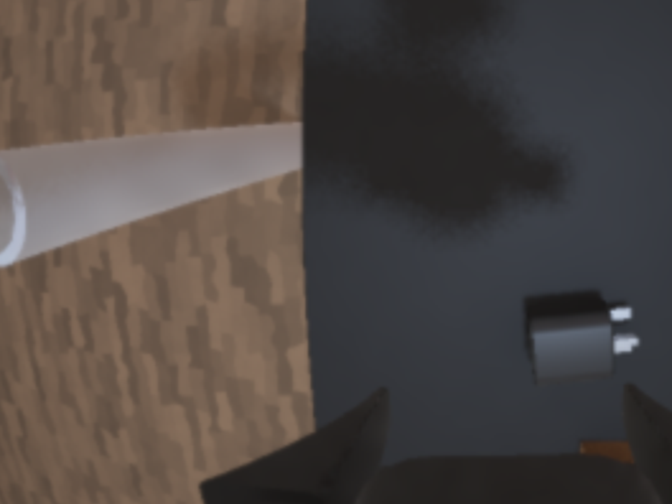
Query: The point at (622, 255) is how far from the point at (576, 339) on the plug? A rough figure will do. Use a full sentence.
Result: As the crow flies, the point at (576, 339) on the plug to the point at (622, 255) is 6 cm.
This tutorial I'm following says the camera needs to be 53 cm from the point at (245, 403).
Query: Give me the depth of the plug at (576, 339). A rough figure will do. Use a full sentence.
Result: The camera sees the plug at (576, 339) at a depth of 30 cm.
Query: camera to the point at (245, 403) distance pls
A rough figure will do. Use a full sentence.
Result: Along the camera's viewing axis, the point at (245, 403) is 134 cm out.
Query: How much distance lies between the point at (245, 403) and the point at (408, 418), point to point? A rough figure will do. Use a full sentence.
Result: The straight-line distance between the point at (245, 403) and the point at (408, 418) is 102 cm.
